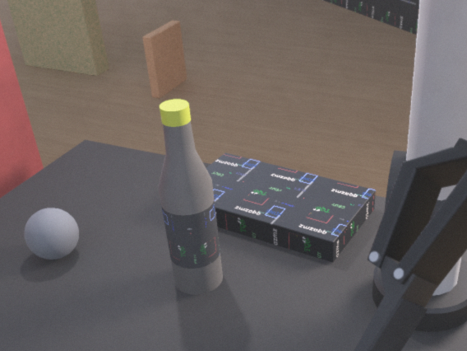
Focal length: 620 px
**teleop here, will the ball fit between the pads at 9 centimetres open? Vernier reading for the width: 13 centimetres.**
No.

